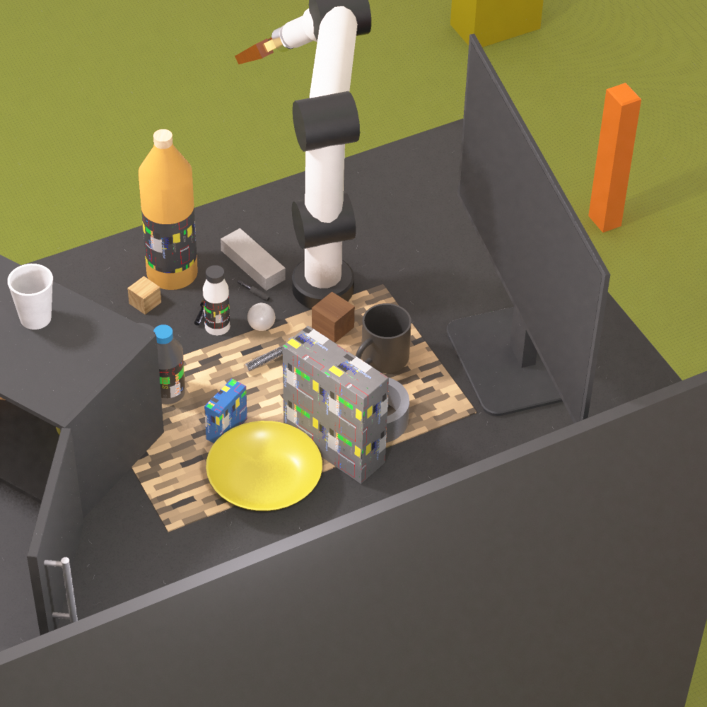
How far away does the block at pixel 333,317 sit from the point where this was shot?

around 3.34 m

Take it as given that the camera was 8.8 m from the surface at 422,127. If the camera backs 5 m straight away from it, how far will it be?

13.8 m

